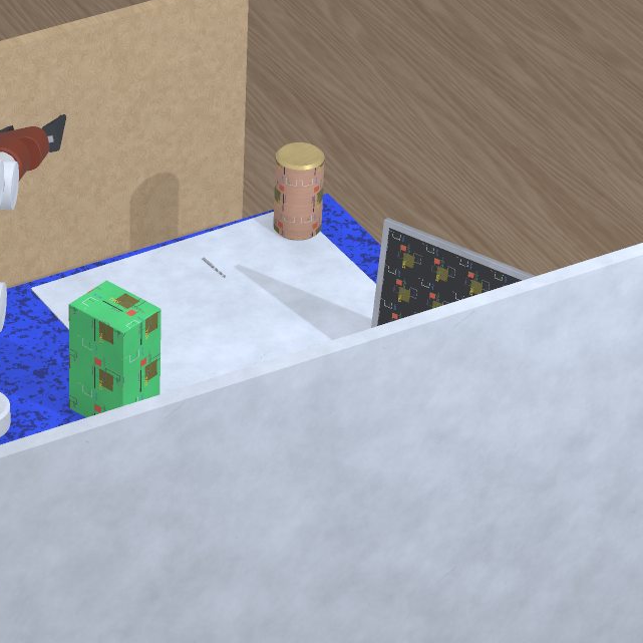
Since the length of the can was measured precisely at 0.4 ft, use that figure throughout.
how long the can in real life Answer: 0.4 ft
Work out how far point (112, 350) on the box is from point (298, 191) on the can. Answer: 1.5 ft
